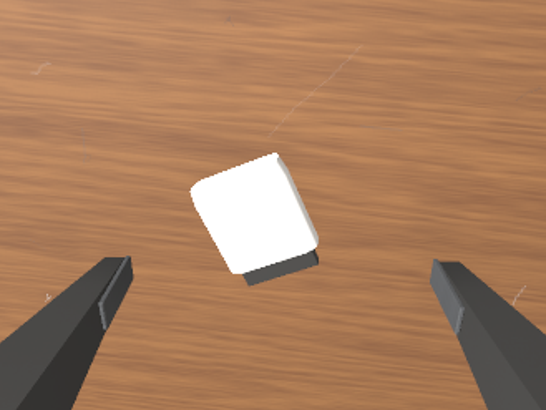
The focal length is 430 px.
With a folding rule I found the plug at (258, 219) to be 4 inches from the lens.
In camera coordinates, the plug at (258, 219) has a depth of 4 inches.
